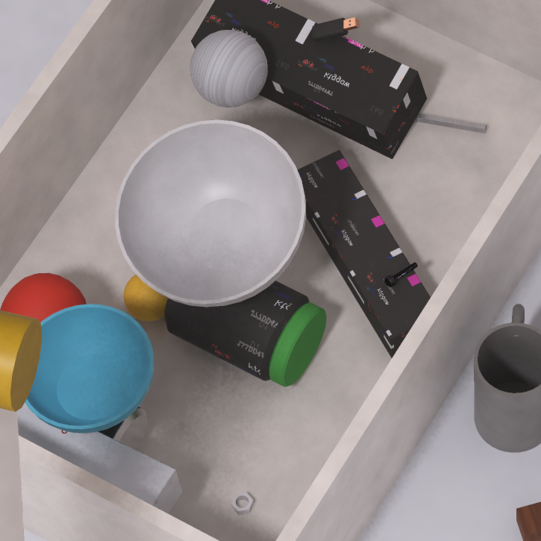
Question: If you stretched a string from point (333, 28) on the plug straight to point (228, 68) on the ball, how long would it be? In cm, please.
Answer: approx. 11 cm

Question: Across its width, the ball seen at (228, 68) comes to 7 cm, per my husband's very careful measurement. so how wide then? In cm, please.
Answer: 7 cm

